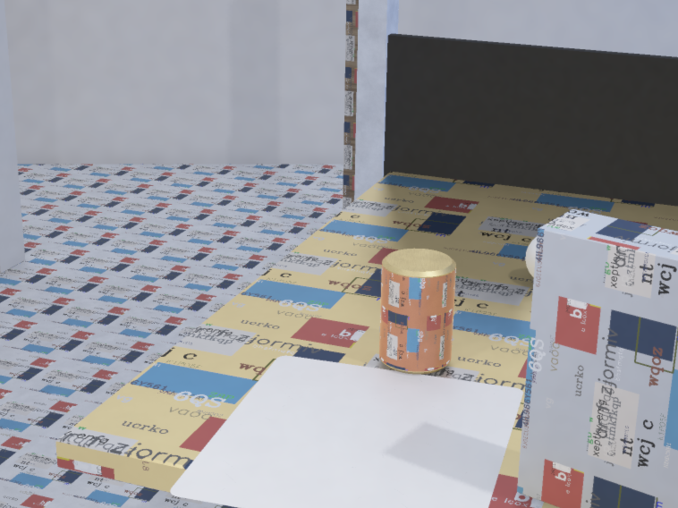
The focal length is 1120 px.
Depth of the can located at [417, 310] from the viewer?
109.5cm
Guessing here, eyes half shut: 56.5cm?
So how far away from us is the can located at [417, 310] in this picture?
109.5cm
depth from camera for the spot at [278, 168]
455.4cm
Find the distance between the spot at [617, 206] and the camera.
165.7cm
